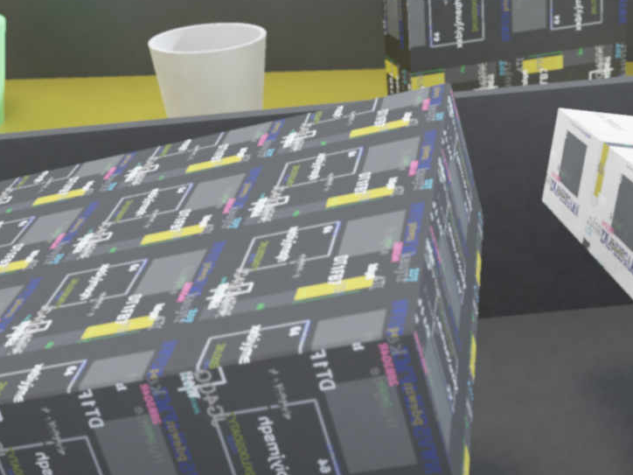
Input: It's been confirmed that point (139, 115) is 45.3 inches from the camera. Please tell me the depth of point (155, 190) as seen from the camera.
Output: 19.7 inches.
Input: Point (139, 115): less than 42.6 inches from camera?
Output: No.
